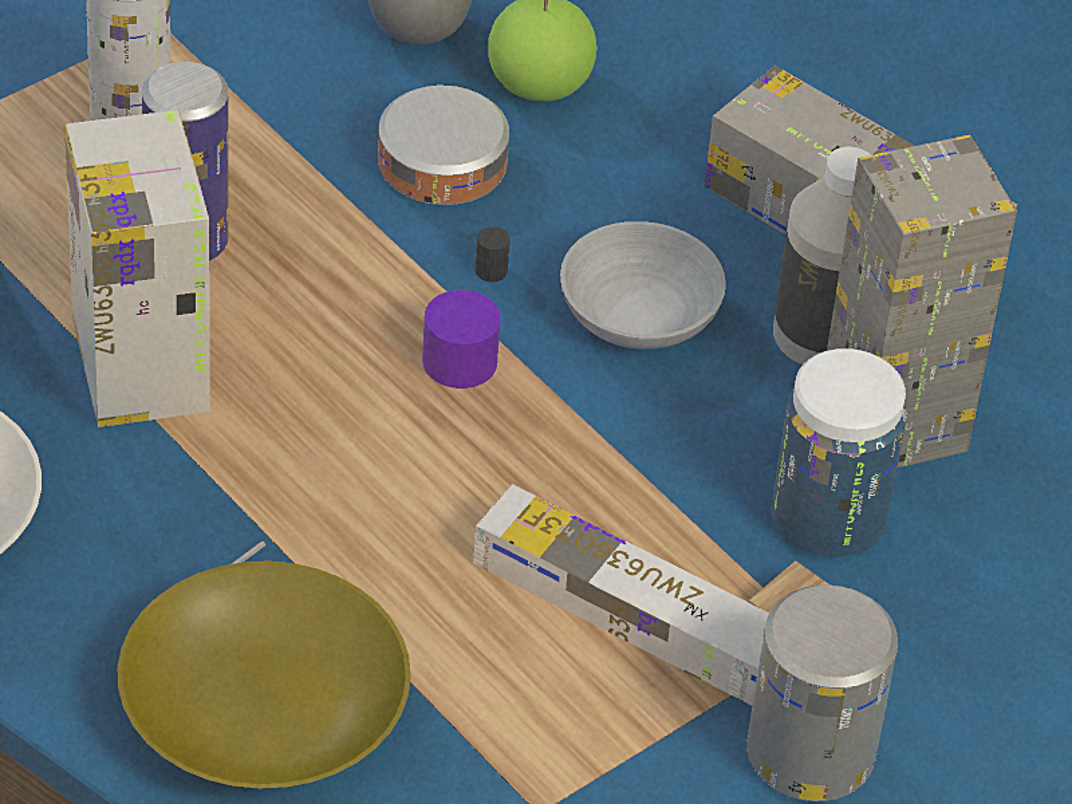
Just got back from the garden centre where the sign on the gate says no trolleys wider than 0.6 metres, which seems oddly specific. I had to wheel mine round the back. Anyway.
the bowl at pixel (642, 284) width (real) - 0.1 metres
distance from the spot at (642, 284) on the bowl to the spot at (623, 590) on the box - 0.3 metres
